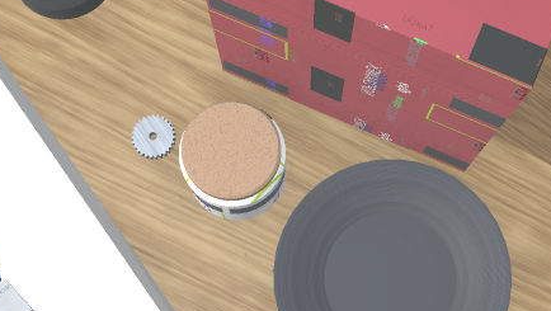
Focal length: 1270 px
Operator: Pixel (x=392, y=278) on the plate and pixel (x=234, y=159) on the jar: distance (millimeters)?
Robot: 174 millimeters
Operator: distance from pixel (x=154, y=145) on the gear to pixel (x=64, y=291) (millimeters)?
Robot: 133 millimeters
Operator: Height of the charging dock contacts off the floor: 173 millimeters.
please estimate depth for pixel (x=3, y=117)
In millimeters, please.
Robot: 1015 millimeters
